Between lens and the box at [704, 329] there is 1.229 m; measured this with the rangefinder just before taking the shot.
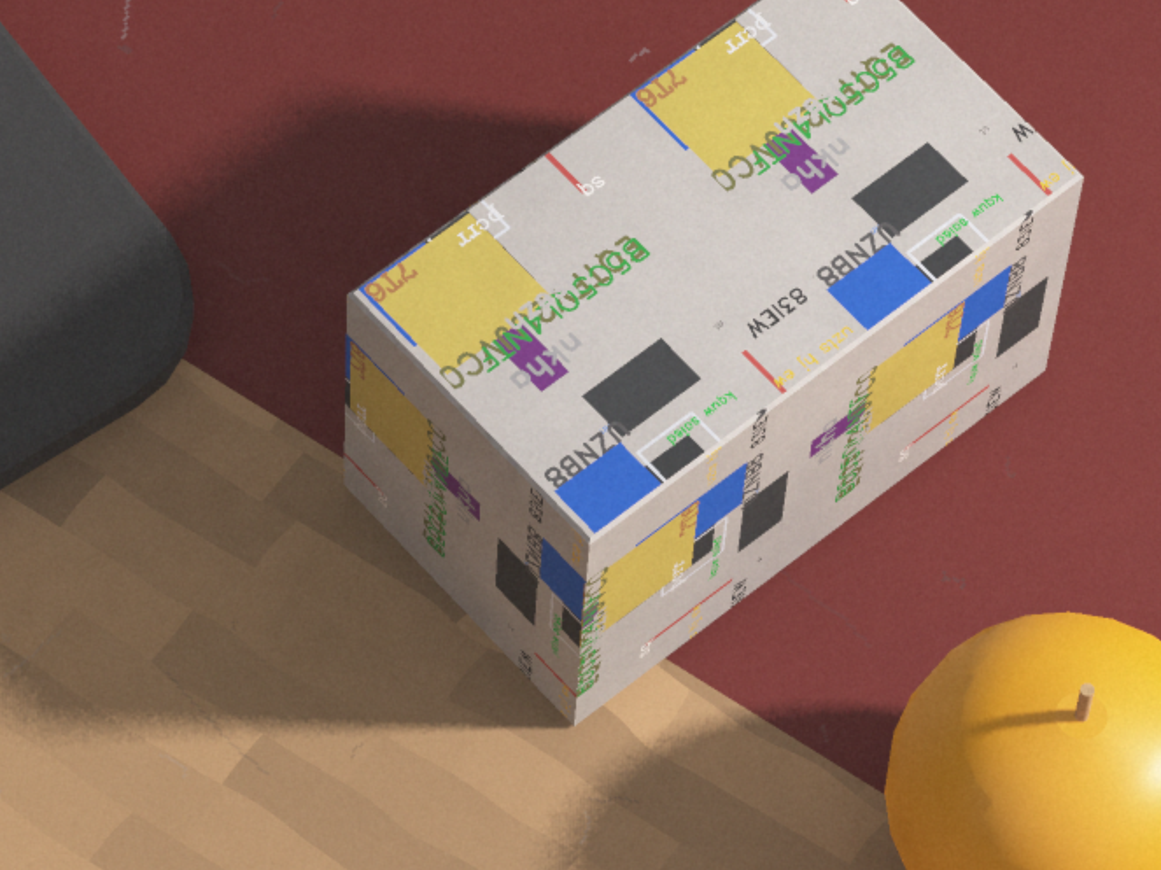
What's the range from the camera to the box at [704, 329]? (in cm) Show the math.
Distance from the camera ≈ 122.9 cm (your figure)
There's nothing to calculate: the depth is 122.9 cm.
